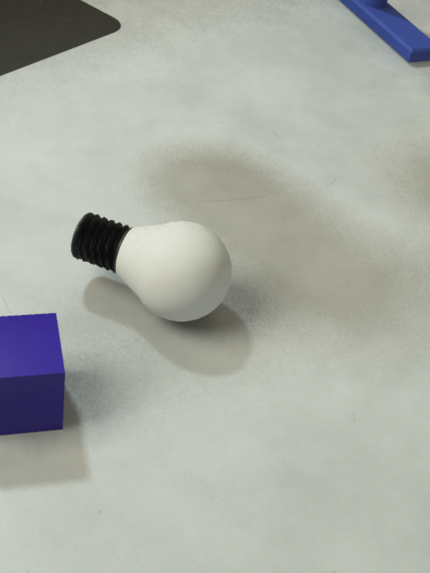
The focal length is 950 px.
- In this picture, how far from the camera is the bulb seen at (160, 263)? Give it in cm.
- 45.9 cm
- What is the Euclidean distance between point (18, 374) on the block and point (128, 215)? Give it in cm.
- 17.4 cm
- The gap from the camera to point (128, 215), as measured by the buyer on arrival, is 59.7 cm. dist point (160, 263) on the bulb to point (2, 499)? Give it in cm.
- 14.2 cm
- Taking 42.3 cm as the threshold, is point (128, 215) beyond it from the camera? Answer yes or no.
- Yes
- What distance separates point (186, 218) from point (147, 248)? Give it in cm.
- 10.3 cm
